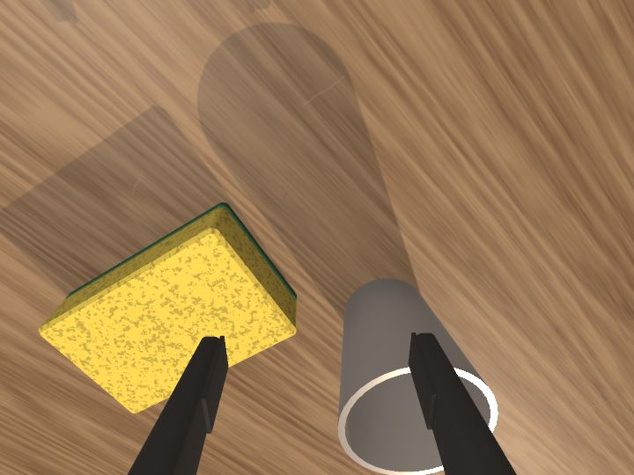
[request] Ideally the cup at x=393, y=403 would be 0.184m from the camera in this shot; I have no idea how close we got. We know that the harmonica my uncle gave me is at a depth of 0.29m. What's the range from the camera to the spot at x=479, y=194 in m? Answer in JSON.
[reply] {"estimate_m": 0.215}
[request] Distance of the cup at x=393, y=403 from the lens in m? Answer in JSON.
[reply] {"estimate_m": 0.219}
